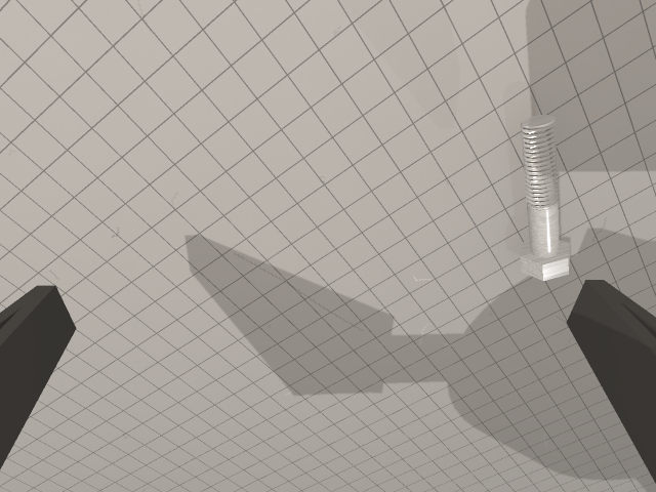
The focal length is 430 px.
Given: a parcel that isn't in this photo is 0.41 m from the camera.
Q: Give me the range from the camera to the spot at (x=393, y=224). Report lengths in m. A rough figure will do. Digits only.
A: 0.13
